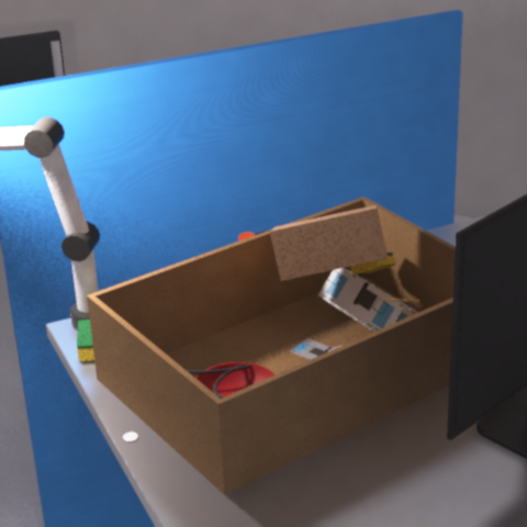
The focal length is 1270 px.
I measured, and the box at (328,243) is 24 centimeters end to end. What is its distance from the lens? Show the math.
Physical size = 24.0 cm (given)
Edges: (276, 254), (381, 231)
Apparent size = √((381 - 276)² + (254 - 231)²) = 107 px
Distance from the camera = focal length × physical size / apparent size = 1270 × 24.0 / 107 = 284.9 cm
